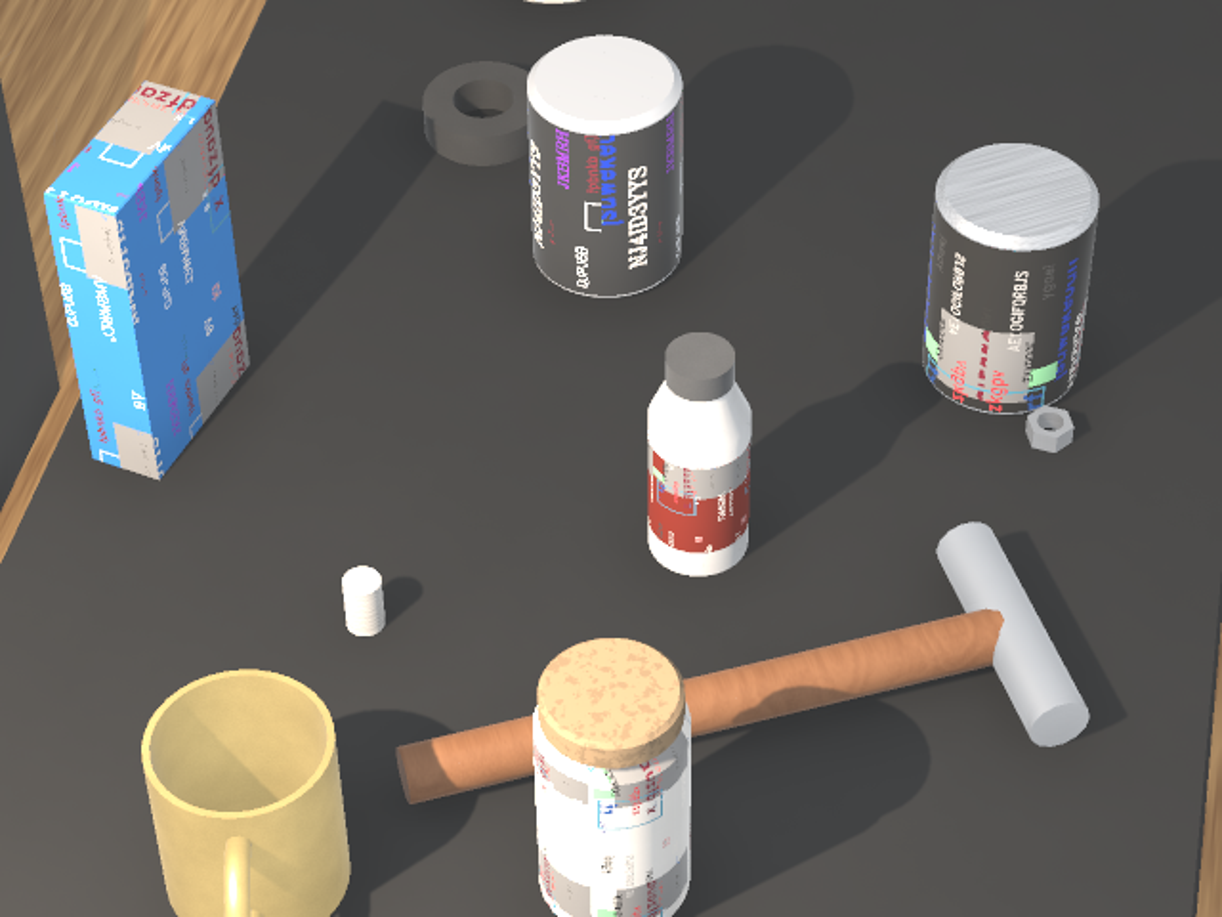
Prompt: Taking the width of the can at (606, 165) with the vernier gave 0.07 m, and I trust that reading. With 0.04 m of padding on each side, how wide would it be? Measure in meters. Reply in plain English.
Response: That comes to 0.15 m.

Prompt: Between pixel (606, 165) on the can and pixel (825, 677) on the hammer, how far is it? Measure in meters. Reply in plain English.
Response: Straight line: 0.28 m.

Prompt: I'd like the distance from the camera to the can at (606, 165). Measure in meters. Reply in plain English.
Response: It's 1.4 m away.

